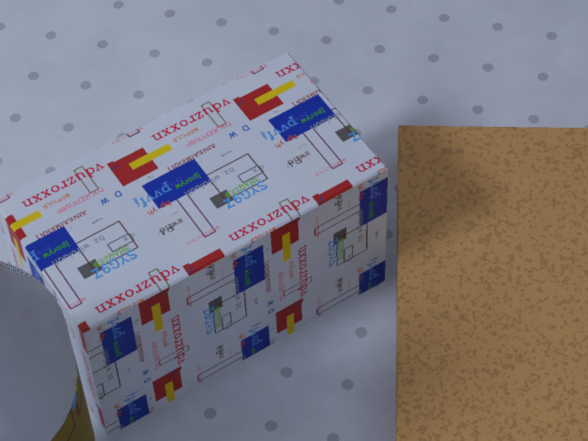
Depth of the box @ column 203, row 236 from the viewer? 25.1 inches
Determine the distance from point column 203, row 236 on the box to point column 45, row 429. 4.9 inches
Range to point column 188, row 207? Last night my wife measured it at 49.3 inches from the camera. 49.3 inches
